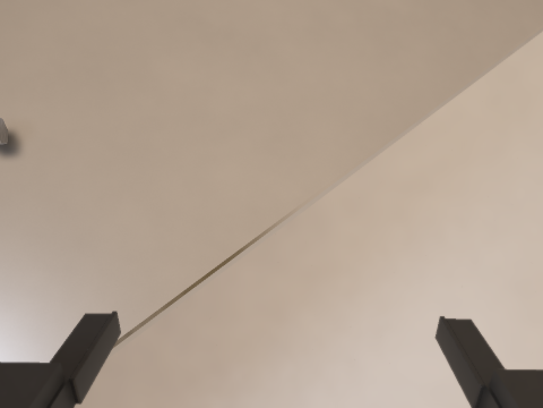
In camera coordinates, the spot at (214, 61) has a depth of 27.5 cm.
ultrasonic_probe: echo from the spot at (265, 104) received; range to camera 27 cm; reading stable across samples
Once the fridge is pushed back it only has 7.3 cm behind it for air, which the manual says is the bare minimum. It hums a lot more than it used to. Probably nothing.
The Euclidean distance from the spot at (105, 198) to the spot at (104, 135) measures 4.4 cm.
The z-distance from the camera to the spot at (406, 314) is 103.1 cm.
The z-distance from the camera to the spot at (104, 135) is 24.4 cm.
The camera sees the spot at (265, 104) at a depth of 27 cm.
